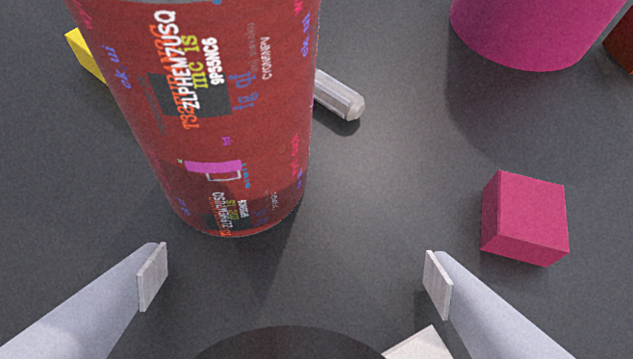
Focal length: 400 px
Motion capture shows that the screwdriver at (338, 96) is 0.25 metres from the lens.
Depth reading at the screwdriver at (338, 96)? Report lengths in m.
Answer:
0.25
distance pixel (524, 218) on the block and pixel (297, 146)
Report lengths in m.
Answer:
0.122
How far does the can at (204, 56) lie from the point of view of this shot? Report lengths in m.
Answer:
0.107
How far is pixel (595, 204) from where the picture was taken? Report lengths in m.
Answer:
0.241
